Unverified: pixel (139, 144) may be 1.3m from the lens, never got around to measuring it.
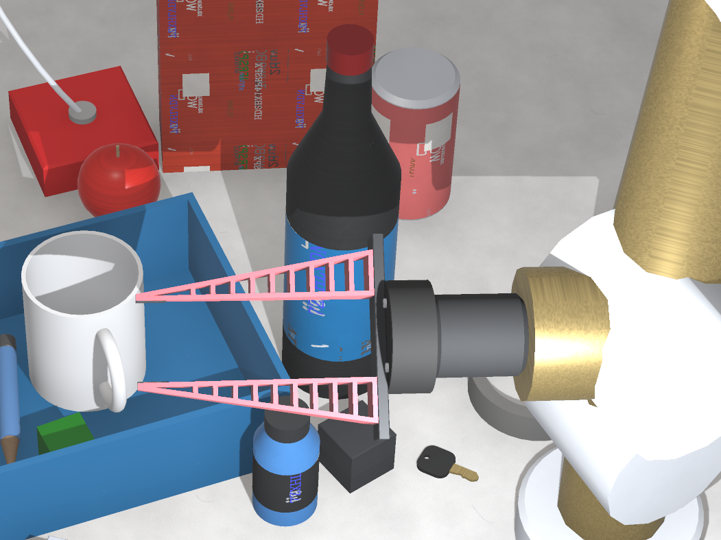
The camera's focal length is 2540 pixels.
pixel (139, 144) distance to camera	1.9m
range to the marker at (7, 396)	1.8m
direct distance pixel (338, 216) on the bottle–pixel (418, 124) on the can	0.2m
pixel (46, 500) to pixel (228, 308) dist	0.2m
